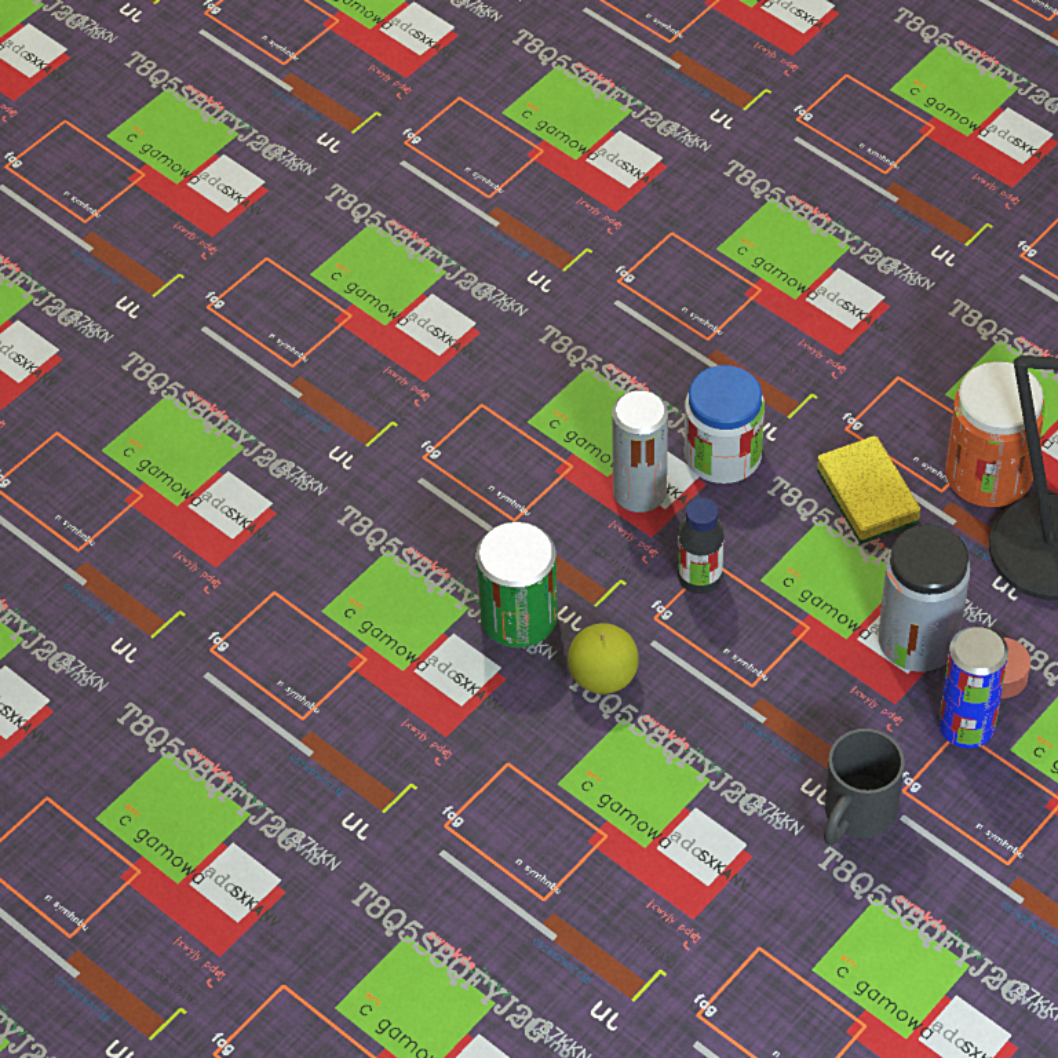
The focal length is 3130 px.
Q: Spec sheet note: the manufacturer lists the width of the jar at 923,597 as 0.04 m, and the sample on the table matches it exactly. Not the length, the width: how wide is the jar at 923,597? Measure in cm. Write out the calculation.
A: True size = 4.0 cm (as stated)
No estimate is needed, so the answer is 4.0 cm.
